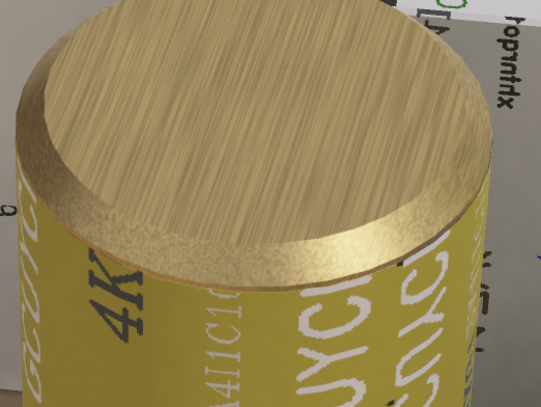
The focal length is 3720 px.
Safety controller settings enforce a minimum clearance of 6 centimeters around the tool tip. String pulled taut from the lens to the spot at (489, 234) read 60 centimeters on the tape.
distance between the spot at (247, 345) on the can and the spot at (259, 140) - 3 centimeters
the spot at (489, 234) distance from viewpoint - 60 centimeters
